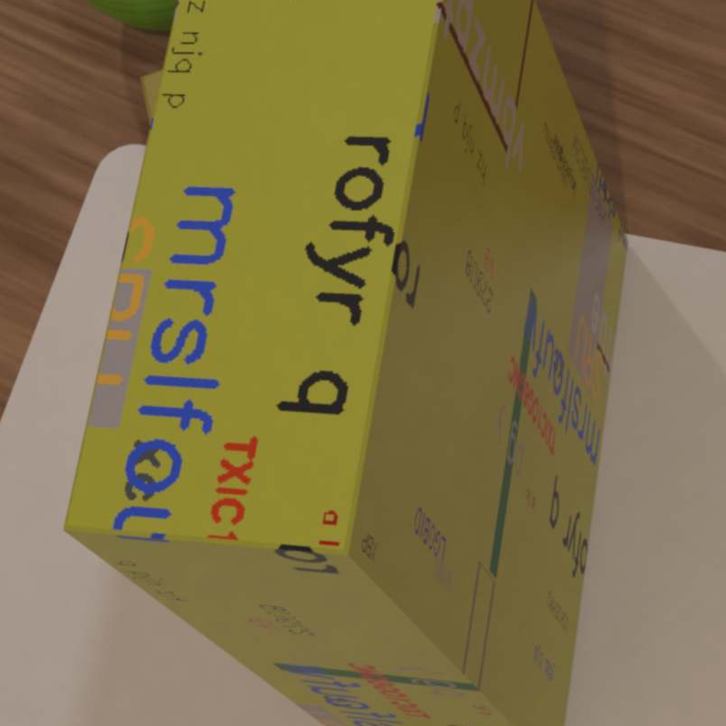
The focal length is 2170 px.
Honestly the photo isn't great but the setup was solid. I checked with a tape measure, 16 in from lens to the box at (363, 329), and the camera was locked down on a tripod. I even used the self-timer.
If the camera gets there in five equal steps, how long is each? That would be 3.2 in.
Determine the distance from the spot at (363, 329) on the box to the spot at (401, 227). 0.9 in
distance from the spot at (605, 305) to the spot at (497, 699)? I get 5.4 in.
